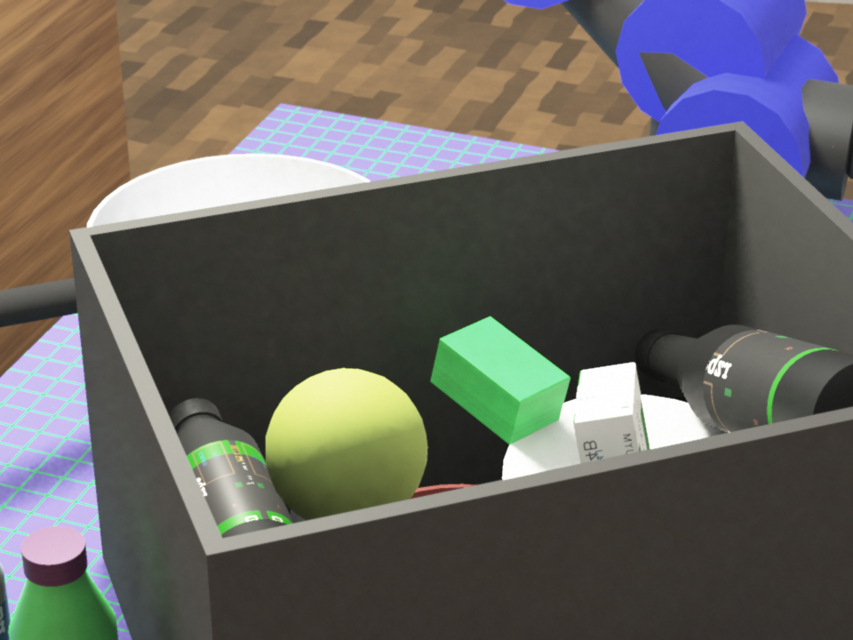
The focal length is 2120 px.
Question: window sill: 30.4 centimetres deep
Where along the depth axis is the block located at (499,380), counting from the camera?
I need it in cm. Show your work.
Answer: True size ≈ 5.0 cm
Opposite edges: (472, 414), (526, 344)
Apparent size = √((526 − 472)² + (414 − 344)²) = 88 px
Distance = focal length × true size / apparent size = 2120 × 5.0 / 88 = 120.5 cm
